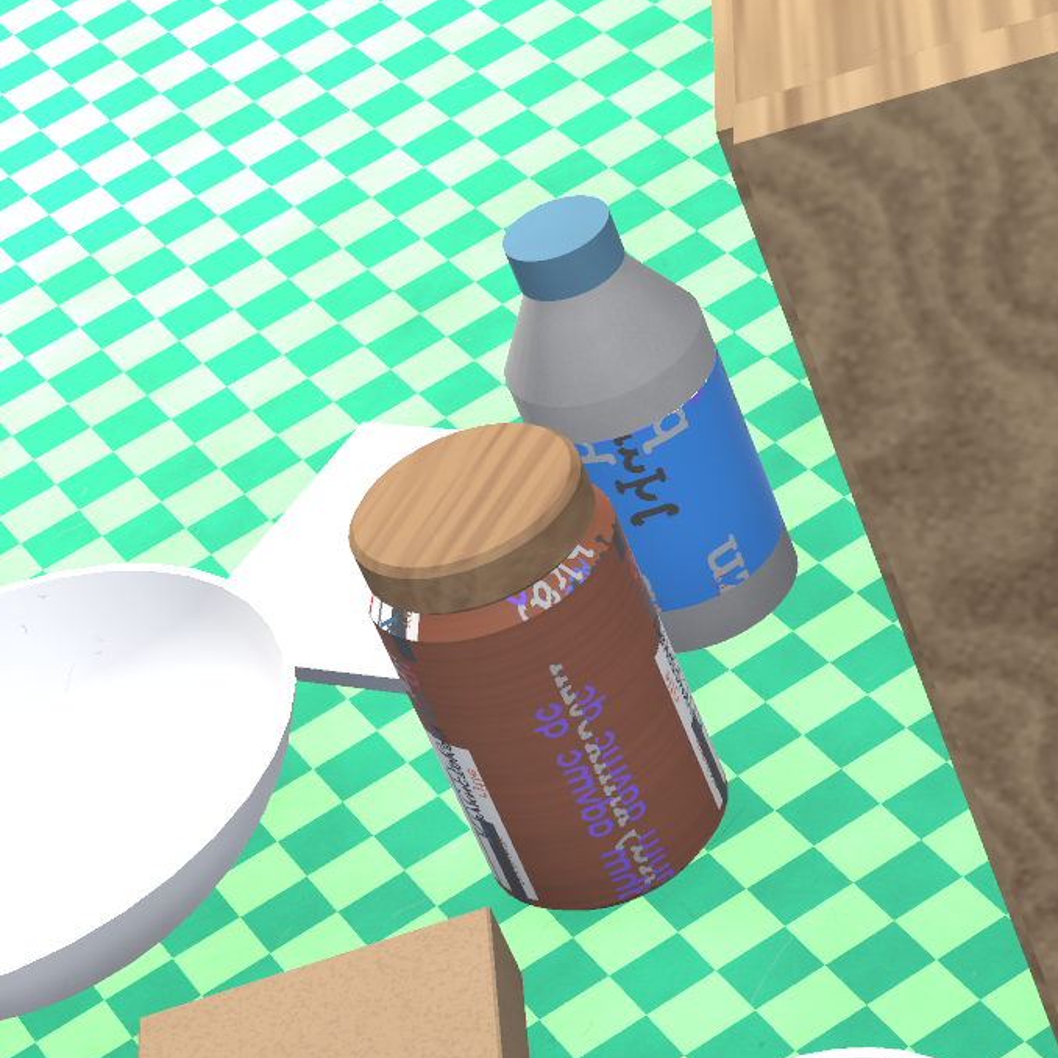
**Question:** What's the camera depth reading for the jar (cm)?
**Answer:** 102 cm.

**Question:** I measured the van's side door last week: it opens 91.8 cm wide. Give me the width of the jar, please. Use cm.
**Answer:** 6.5 cm or so.

